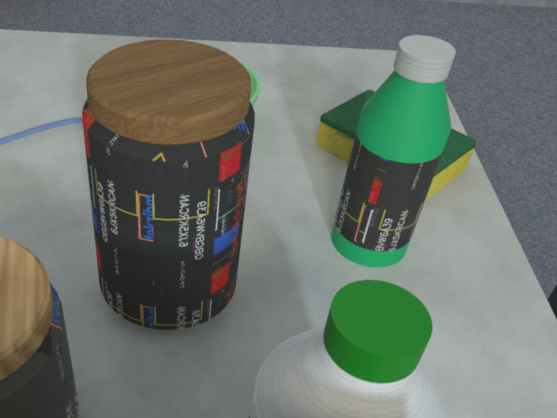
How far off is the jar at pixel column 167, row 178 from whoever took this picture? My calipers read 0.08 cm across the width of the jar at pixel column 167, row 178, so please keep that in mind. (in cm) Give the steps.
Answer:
0.08 cm can't be right, so I'll go by the picture.
True span ≈ 8.0 cm
Opposite edges: (89, 184), (246, 184)
Span in pixels = 246 - 89 = 157 px
Focal length ≈ 630 px
Distance = focal length × true span / span in pixels = 630 × 8.0 / 157 = 32.1 cm
